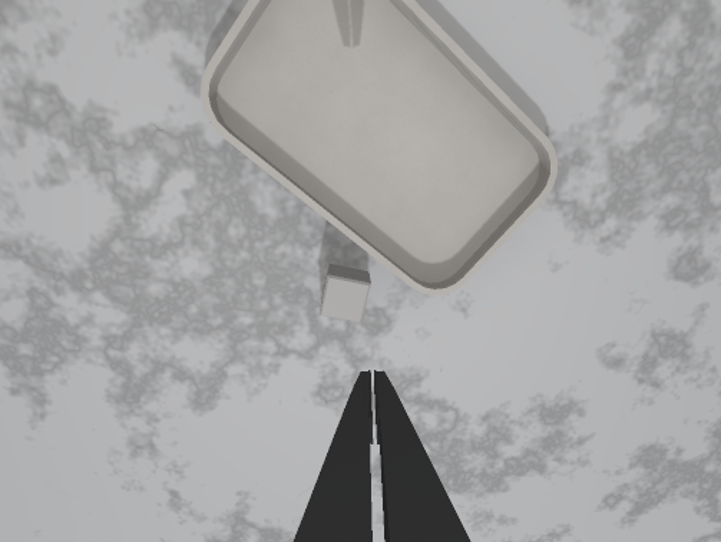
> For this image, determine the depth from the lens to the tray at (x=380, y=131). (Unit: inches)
About 7.6in.
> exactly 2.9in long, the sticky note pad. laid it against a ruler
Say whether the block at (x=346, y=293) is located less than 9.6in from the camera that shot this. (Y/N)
Y.
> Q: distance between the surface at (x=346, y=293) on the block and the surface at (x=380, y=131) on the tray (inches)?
About 3.5in.
